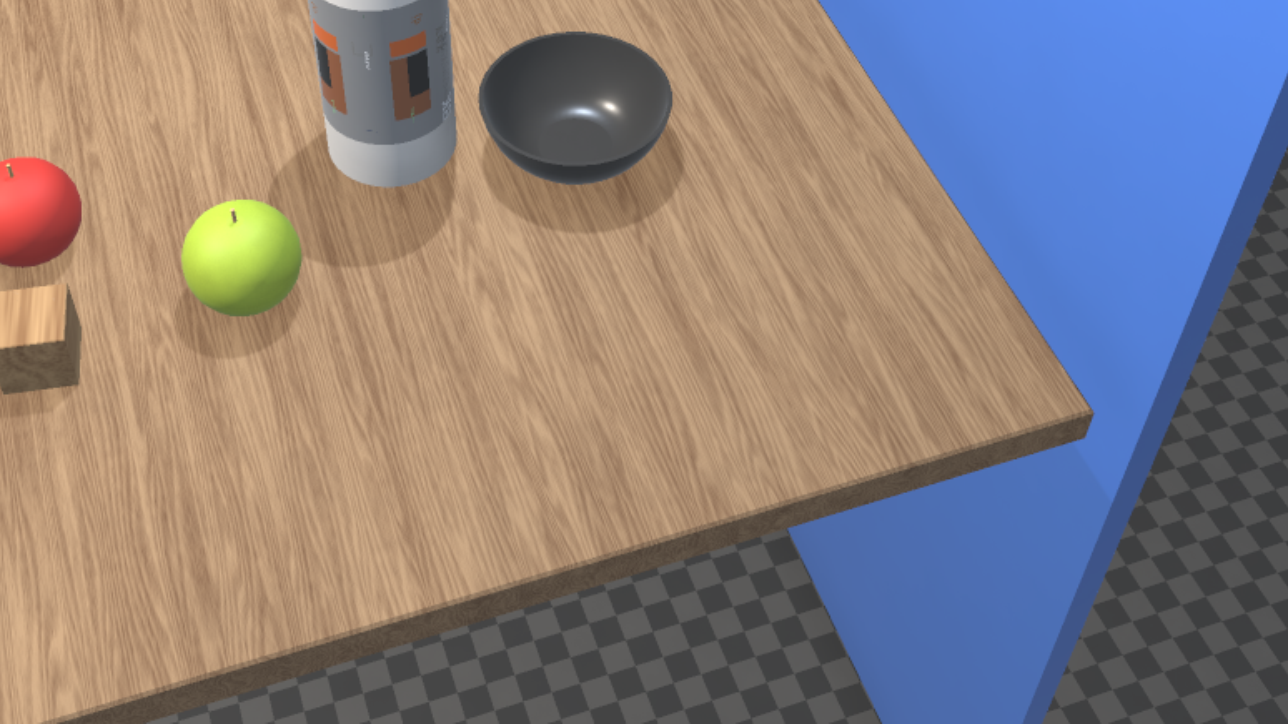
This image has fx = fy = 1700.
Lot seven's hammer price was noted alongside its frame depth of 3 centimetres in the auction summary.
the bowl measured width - 12.8 centimetres.
